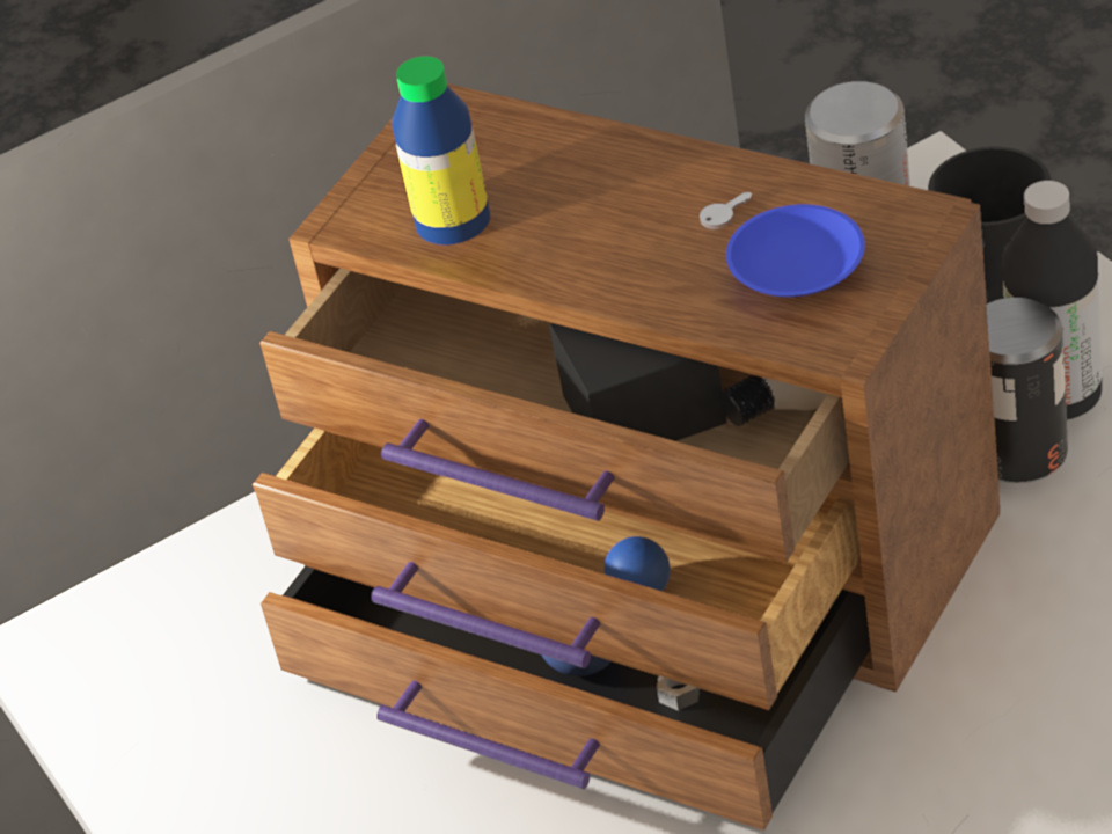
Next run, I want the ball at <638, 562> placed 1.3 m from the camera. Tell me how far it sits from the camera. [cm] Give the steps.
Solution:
Actual size ≈ 4.0 cm
Edges: (609, 551), (670, 569)
Size in pixels = √((670 − 609)² + (569 − 551)²) = 64 px
Focal length ≈ 3030 px
Depth = focal length × actual size ÷ size in pixels = 3030 × 4.0 ÷ 64 = 189.4 cm
